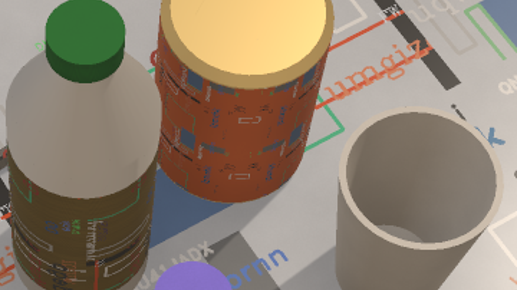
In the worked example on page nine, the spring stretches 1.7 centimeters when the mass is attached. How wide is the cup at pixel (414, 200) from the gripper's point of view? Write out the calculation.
Depth ≈ 75.5 cm
Edges: (340, 158), (464, 254)
Size in the image = √((464 - 340)² + (254 - 158)²) = 157 px
Focal length ≈ 1810 px
Actual size = depth × size in the image / focal length = 75.5 × 157 / 1810 = 6.5 cm
